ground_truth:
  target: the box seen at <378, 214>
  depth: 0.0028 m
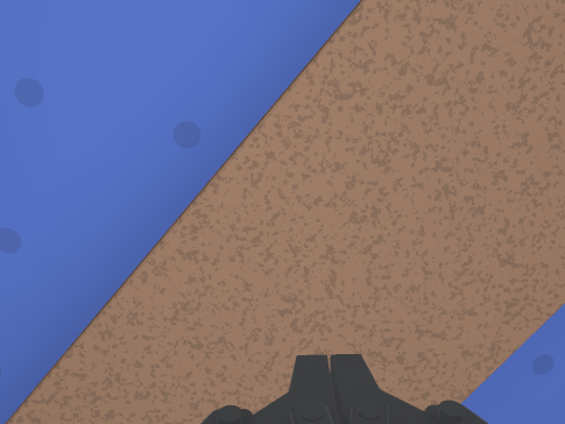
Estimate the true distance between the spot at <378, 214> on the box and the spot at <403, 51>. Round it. About 0.05 m.
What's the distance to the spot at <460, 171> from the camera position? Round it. About 0.15 m.
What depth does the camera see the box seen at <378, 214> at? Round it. 0.0028 m can't be right. It looks like about 0.16 m.
